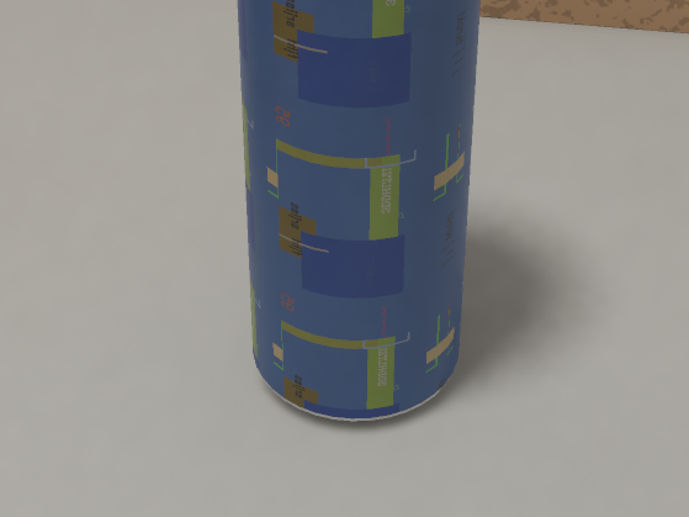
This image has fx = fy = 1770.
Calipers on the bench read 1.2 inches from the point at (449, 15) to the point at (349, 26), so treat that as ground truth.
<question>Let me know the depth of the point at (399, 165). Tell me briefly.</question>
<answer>The camera is 20.9 inches from the point at (399, 165).</answer>
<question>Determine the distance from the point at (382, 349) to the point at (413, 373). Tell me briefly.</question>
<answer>Straight line: 0.7 inches.</answer>
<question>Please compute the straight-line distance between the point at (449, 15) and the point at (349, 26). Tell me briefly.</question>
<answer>1.2 inches, going by the figure you gave.</answer>
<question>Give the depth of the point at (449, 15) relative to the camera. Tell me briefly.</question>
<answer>The camera is 19.9 inches from the point at (449, 15).</answer>
